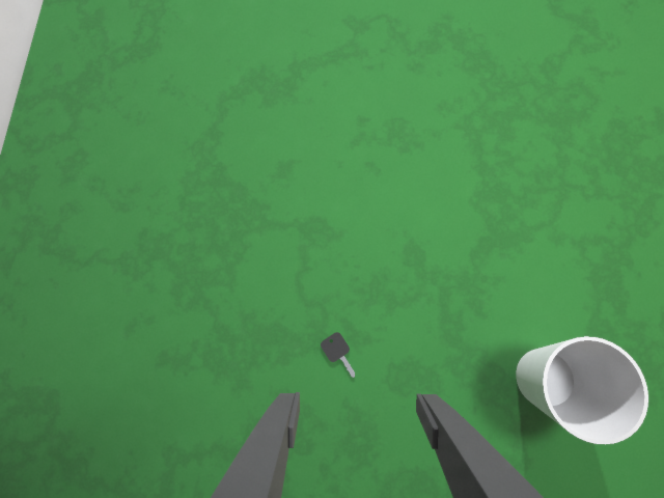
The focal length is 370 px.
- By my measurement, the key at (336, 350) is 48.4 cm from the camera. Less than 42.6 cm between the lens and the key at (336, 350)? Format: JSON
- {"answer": false}
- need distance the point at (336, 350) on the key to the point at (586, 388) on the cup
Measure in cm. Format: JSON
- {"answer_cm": 30.2}
